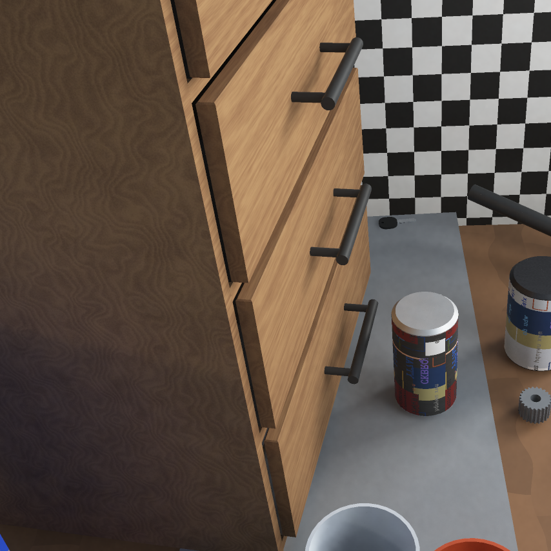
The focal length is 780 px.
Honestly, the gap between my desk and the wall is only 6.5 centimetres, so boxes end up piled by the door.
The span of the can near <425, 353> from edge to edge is 6.4 centimetres.
